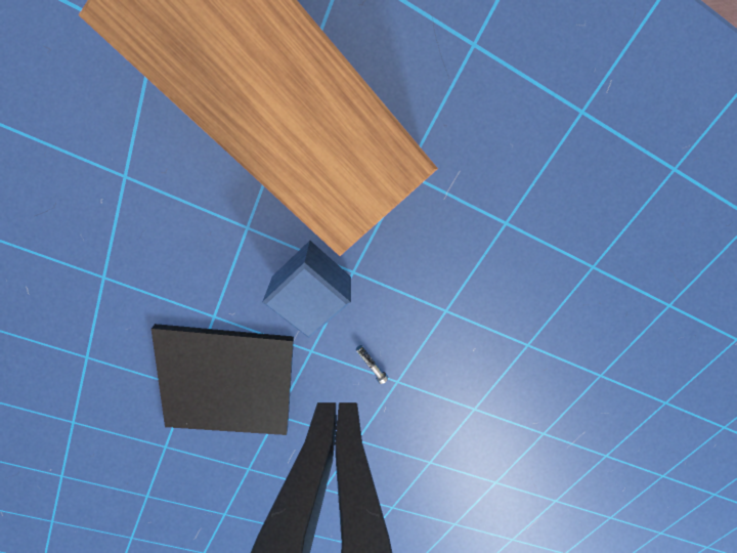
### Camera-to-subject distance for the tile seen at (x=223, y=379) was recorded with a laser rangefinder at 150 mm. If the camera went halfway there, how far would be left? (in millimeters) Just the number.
75

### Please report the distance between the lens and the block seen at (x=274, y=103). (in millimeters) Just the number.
86

